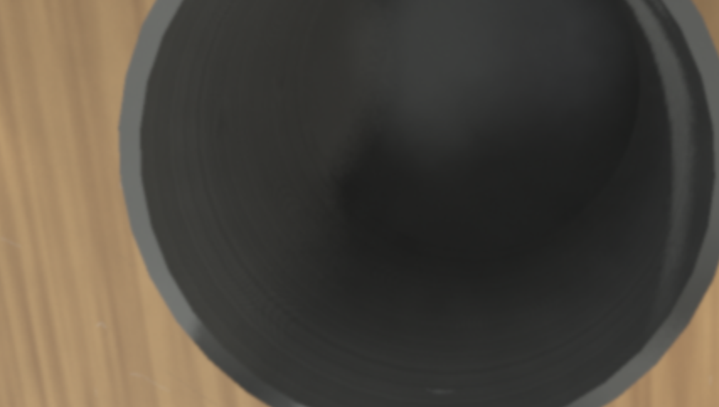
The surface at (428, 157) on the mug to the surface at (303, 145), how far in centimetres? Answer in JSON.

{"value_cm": 3}

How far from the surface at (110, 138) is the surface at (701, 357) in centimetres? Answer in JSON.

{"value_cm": 15.8}

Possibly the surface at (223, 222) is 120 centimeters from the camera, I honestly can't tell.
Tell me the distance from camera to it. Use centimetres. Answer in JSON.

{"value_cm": 15.1}

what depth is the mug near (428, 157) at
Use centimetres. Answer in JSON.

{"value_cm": 20.9}

